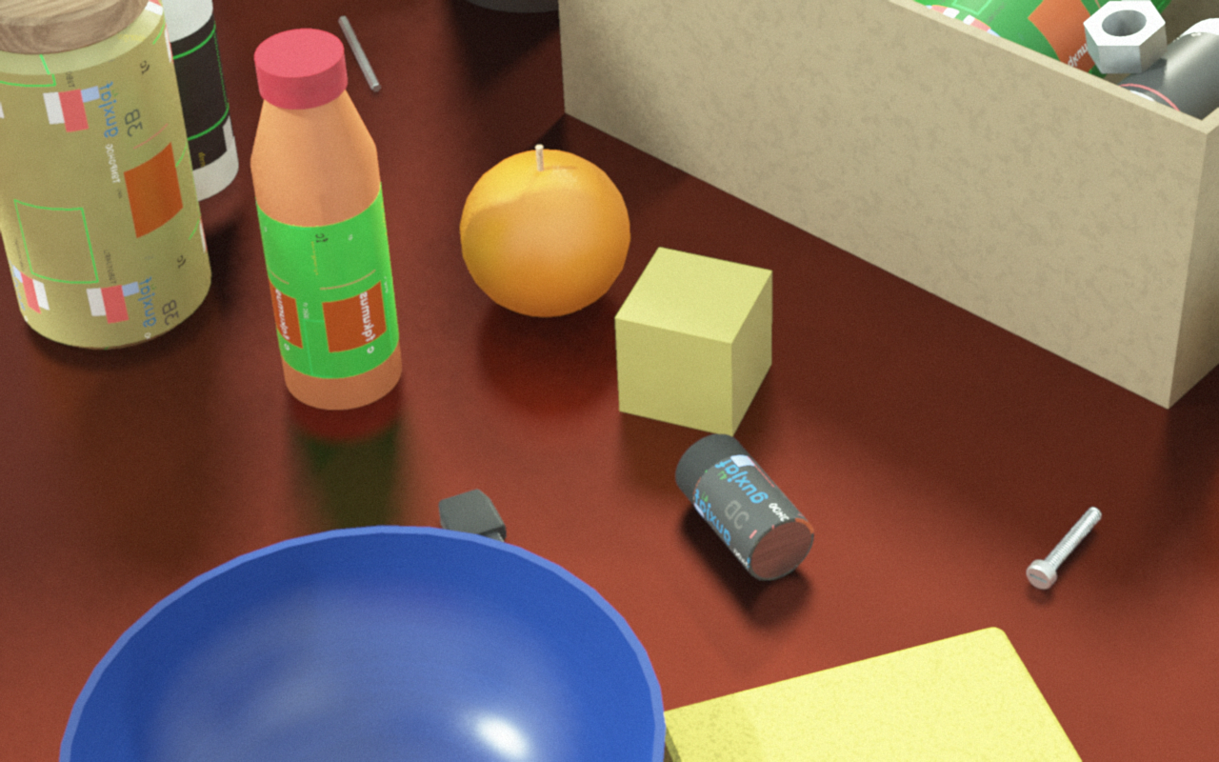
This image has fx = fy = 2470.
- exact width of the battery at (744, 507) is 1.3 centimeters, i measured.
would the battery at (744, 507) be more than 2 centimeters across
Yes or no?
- no
